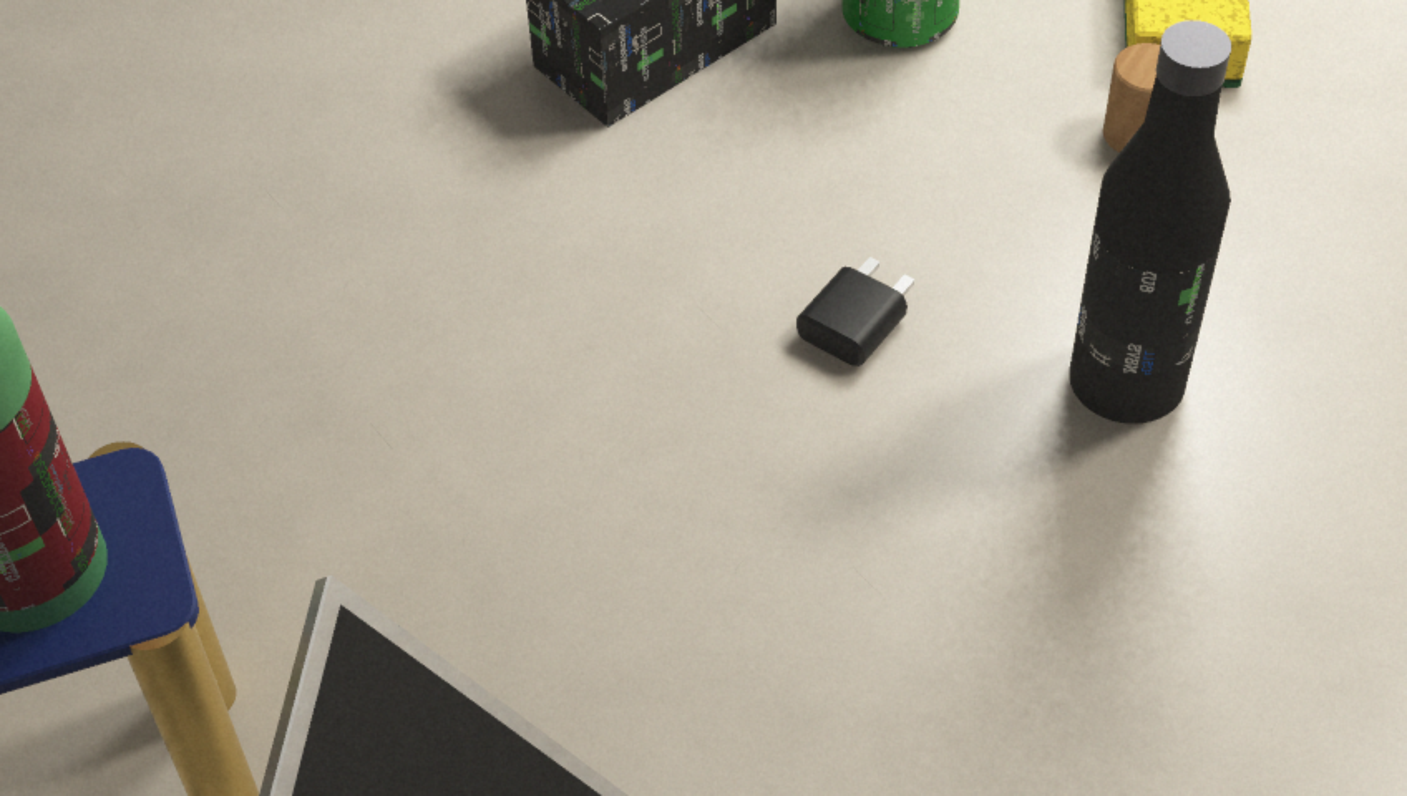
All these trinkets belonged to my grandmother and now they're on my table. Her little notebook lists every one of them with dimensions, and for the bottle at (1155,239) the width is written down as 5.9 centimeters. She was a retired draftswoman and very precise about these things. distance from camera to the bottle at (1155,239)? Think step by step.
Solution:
Real size ≈ 5.9 cm (given)
Edges: (1097, 207), (1222, 236)
Size in pixels = √((1222 − 1097)² + (236 − 207)²) = 128 px
Focal length ≈ 2180 px
Depth = focal length × real size ÷ size in pixels = 2180 × 5.9 ÷ 128 = 100.5 cm
